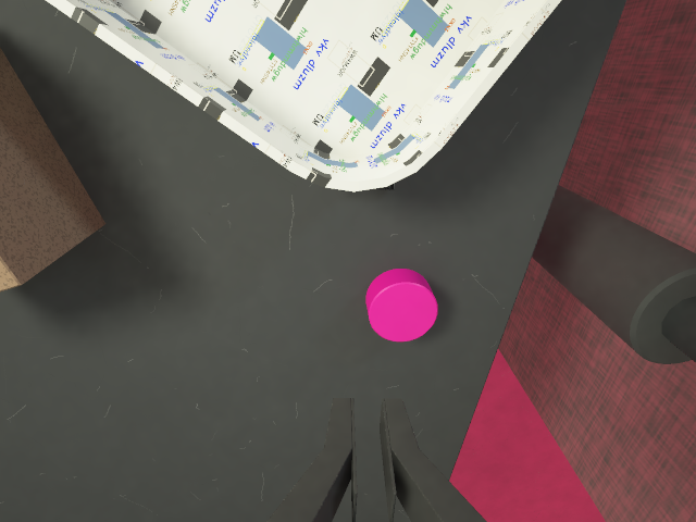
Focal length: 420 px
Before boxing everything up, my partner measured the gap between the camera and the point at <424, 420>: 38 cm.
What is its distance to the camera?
The camera is 38 cm from the point at <424, 420>.
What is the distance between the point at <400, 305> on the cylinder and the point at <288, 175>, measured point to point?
It comes to 11.9 cm.
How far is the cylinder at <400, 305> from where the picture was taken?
30 cm from the camera.
